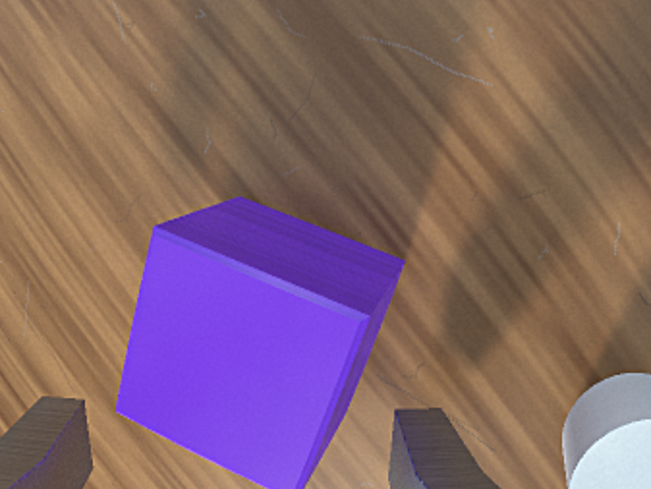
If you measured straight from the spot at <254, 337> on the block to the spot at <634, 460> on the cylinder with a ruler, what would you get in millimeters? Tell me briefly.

Estimated: 74 millimetres.

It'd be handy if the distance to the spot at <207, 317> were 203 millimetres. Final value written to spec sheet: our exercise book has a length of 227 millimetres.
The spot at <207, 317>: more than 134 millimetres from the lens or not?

No

